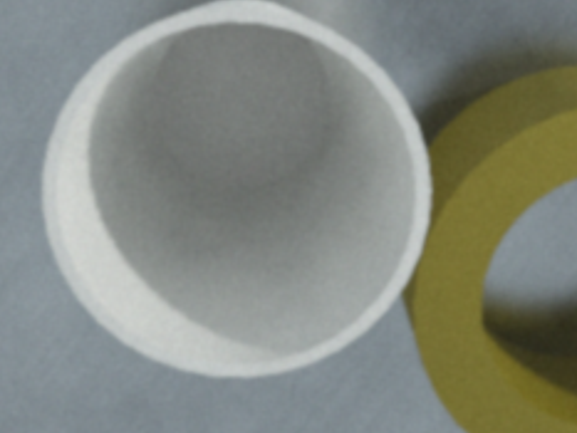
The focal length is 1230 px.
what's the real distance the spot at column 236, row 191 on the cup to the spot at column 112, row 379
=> 7.7 centimetres
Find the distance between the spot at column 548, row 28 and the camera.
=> 36.1 centimetres
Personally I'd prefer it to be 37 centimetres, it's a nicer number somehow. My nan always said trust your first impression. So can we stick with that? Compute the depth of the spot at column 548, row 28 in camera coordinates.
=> 36.1 centimetres
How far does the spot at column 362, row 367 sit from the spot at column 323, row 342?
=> 11.8 centimetres
